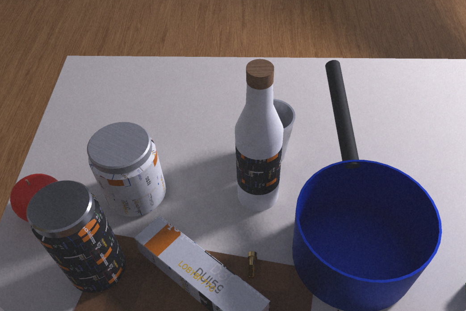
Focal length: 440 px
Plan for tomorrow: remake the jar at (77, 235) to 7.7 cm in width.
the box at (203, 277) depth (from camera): 53.3 cm
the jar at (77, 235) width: 6.9 cm
